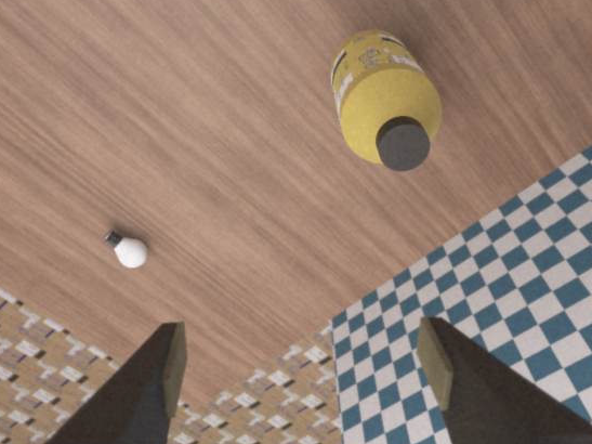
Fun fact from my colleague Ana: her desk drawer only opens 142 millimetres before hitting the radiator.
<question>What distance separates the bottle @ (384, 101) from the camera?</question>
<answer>319 millimetres, roughly.</answer>
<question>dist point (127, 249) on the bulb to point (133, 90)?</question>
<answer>About 152 millimetres, straight-line.</answer>
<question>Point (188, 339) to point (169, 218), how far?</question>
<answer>That's roughly 165 millimetres.</answer>
